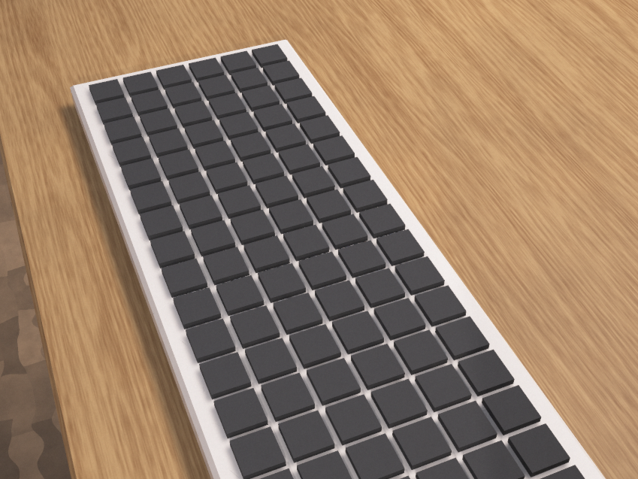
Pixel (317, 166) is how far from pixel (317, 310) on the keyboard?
About 97 millimeters
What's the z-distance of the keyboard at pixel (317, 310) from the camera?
About 364 millimeters
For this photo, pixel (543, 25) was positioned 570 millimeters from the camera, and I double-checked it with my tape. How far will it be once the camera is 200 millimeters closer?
370 millimeters
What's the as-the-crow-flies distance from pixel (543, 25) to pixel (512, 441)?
About 335 millimeters
